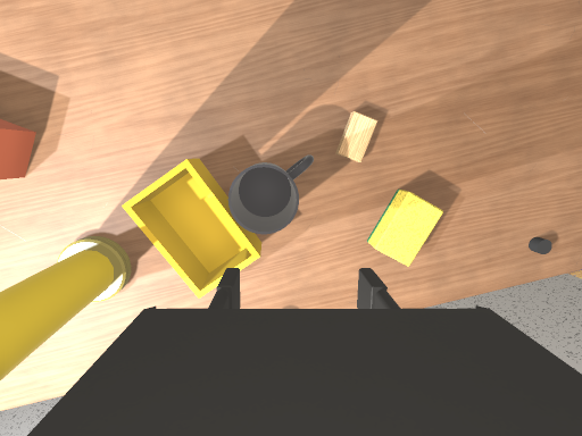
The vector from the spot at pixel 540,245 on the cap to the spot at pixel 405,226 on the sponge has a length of 9 inches.
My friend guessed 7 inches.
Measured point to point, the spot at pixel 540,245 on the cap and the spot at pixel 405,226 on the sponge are 9 inches apart.
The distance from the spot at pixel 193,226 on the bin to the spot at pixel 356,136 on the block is 10 inches.
